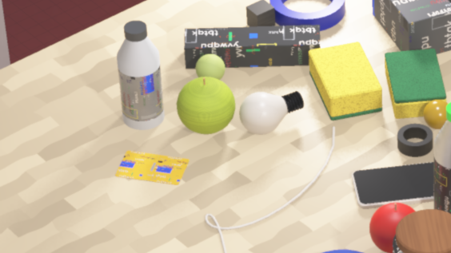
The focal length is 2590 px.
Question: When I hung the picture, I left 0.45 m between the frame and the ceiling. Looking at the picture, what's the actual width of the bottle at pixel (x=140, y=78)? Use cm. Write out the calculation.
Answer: Distance ~ 339.7 cm
Opposite edges: (118, 77), (159, 73)
Apparent size = sqrt((159 - 118)**2 + (77 - 73)**2) = 41 px
Actual size = distance * apparent size / focal length = 339.7 * 41 / 2590 = 5.4 cm
